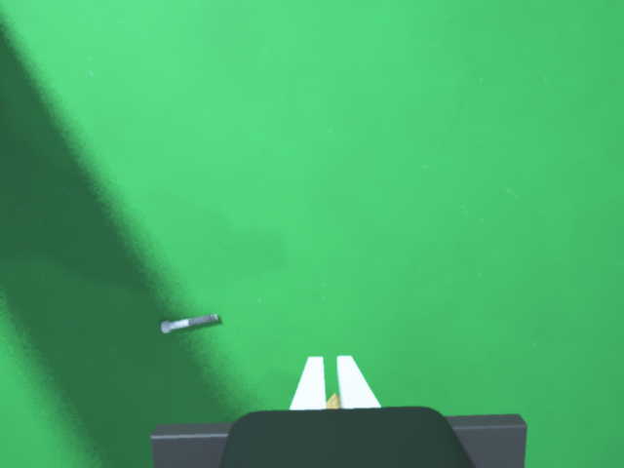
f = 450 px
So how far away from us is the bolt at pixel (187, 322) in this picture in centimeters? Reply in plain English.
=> Relative to the camera, the bolt at pixel (187, 322) sits at a depth of 24.7 centimeters.
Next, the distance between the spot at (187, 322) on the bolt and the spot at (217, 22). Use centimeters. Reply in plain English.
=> Going straight from the spot at (187, 322) on the bolt to the spot at (217, 22) covers 15.9 centimeters.
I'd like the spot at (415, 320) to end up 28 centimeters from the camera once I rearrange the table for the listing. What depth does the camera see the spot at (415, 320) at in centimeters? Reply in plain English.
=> The spot at (415, 320) is at a depth of 25.9 centimeters.
